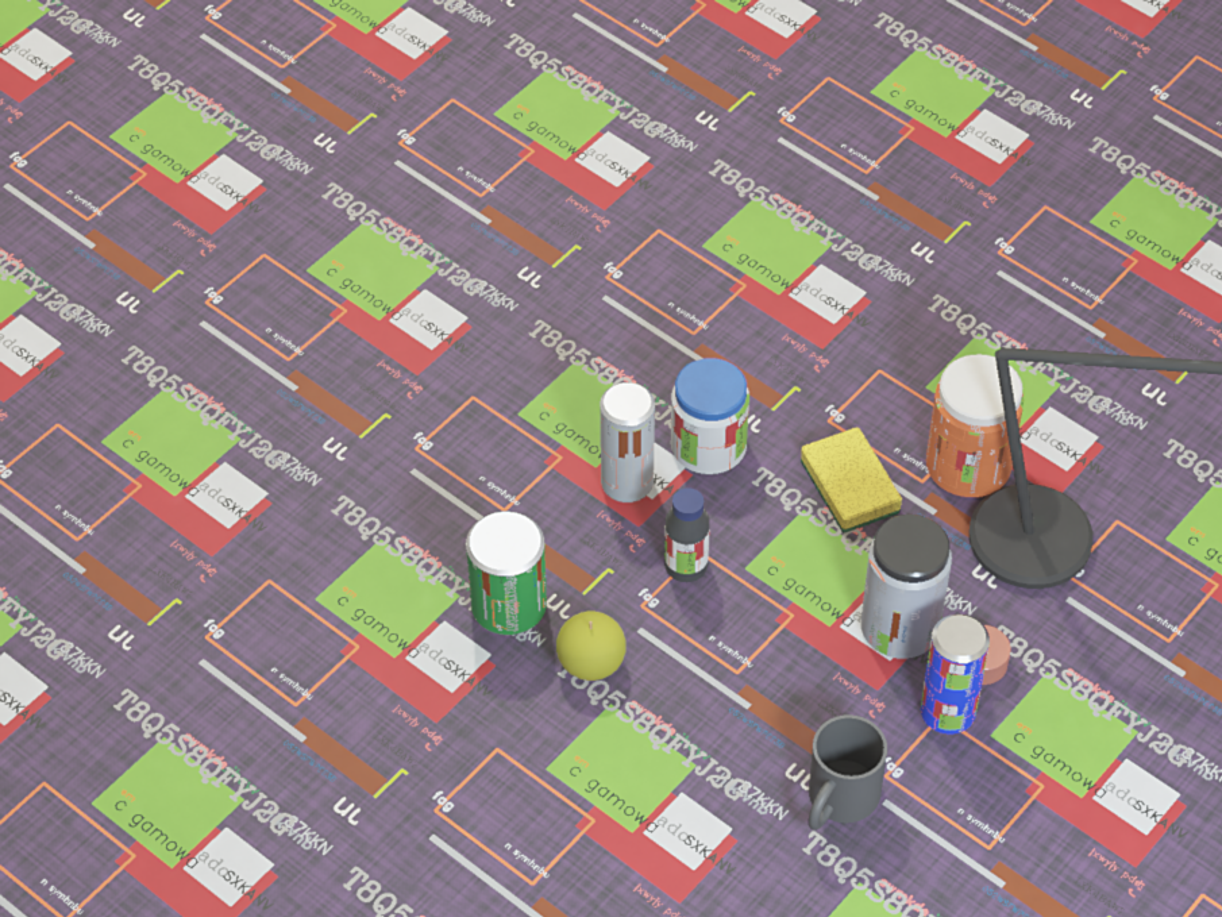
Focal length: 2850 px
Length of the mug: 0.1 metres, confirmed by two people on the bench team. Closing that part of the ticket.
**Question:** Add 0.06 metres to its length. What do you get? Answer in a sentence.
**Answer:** It works out to 0.16 metres.

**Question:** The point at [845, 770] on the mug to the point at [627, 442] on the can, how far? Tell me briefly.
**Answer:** Straight line: 0.39 metres.

